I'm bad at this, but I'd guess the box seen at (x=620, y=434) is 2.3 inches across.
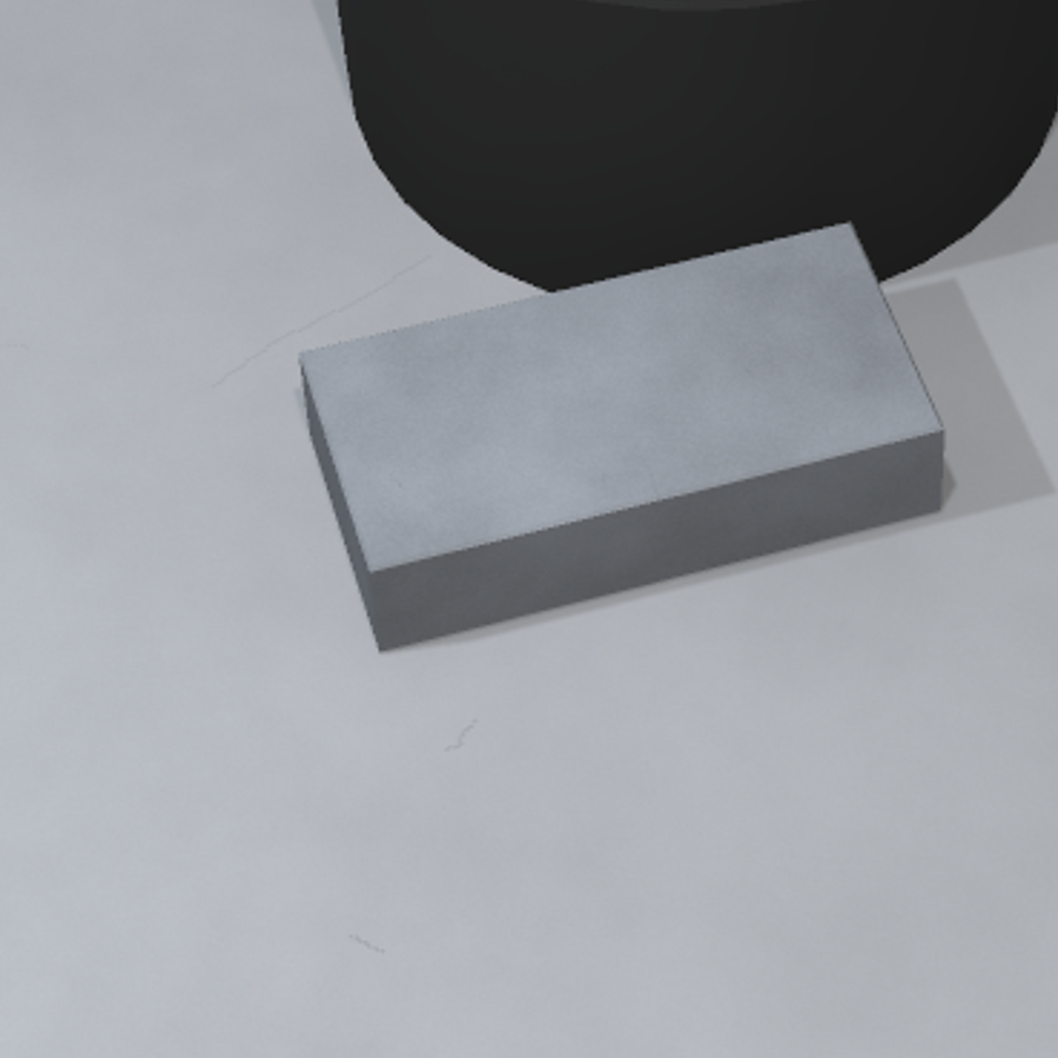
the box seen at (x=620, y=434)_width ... 2.5 inches
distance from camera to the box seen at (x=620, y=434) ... 32.1 inches
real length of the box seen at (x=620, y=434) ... 4.8 inches
